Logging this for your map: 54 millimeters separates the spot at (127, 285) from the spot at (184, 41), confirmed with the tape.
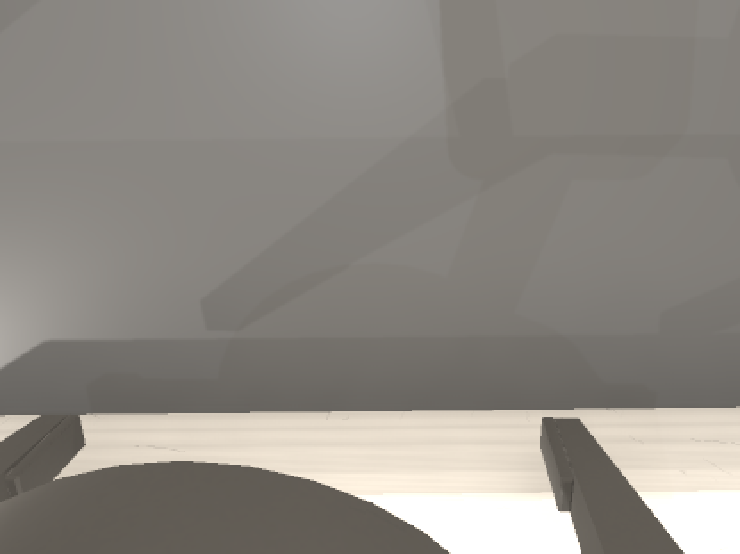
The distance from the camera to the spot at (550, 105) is 111 millimeters.
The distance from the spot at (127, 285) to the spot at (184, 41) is 54 millimeters.
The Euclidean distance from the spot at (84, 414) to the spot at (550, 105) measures 128 millimeters.
